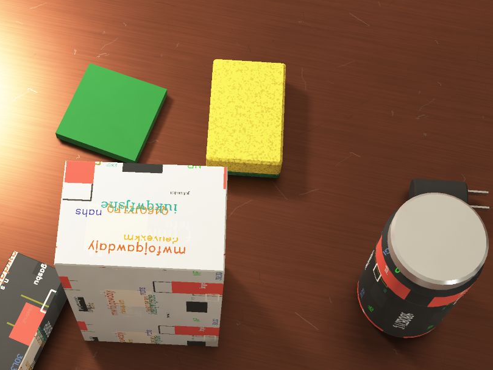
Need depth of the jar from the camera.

61.4 cm

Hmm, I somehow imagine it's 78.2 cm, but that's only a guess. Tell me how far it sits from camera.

61.4 cm

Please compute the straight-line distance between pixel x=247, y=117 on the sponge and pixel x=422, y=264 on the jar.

21.1 cm

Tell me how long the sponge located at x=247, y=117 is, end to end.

9.4 cm

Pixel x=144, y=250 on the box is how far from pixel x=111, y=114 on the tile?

24.7 cm

